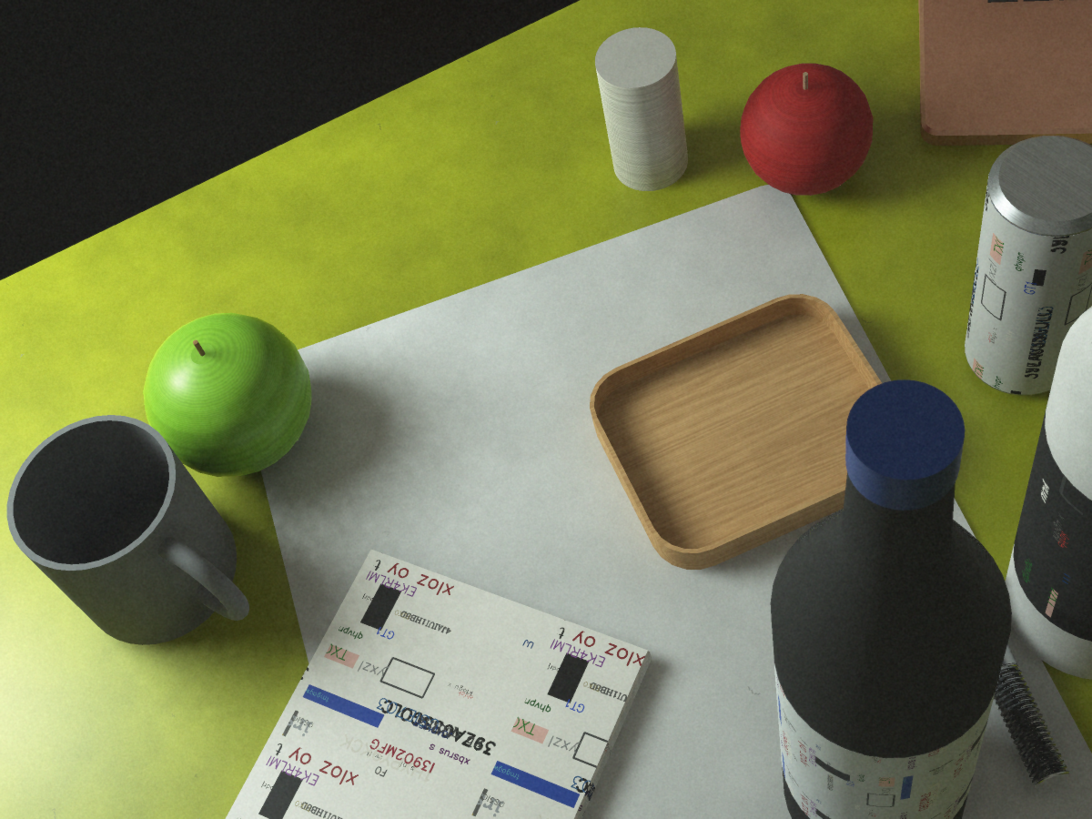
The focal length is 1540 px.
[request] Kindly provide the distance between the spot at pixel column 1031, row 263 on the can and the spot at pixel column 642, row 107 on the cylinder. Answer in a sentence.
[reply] Going straight from the spot at pixel column 1031, row 263 on the can to the spot at pixel column 642, row 107 on the cylinder covers 225 mm.
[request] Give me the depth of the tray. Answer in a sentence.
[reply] Seen from the camera, the tray lies at a depth of 749 mm.
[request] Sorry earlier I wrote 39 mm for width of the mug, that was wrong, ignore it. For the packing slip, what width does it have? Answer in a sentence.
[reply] The width across the mug works out to 76 mm.
